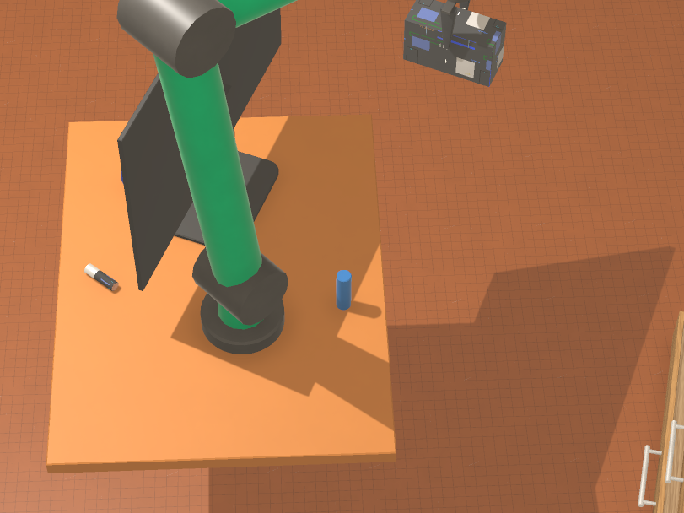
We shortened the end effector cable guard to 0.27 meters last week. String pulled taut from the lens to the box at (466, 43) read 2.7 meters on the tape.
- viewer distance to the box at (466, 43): 2.7 meters
